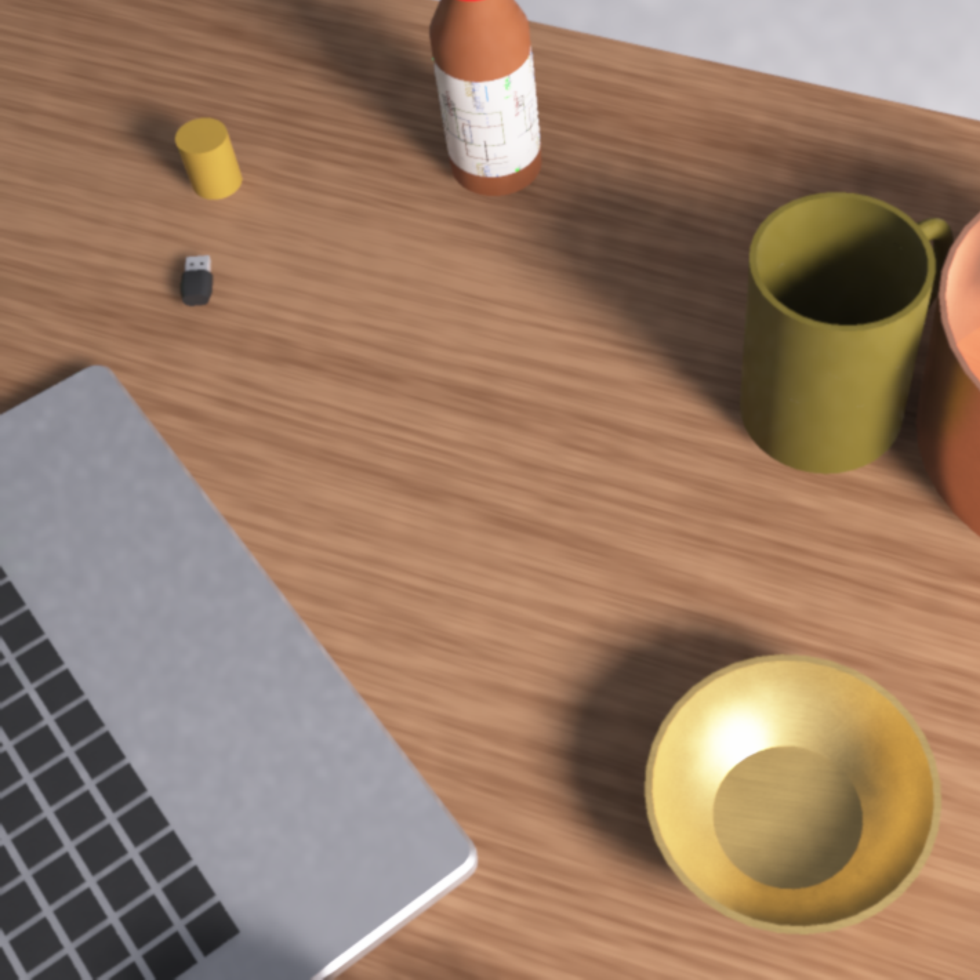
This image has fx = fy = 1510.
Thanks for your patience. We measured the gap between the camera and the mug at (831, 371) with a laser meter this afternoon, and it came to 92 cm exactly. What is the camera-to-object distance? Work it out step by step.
Depth ~ 92.0 cm (given)
Answer: 92.0 cm
